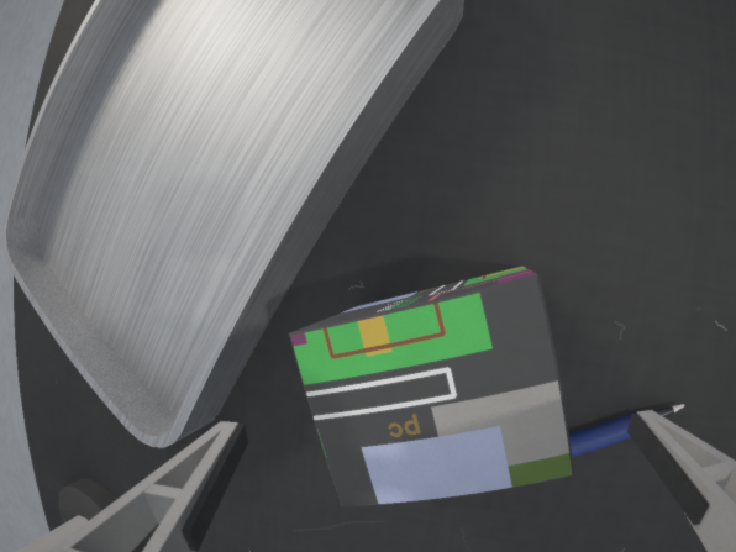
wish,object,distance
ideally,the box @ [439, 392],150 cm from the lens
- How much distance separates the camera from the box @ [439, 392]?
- 10.9 cm
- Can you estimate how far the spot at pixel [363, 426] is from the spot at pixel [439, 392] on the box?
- 2.4 cm
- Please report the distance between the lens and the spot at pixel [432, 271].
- 17.5 cm
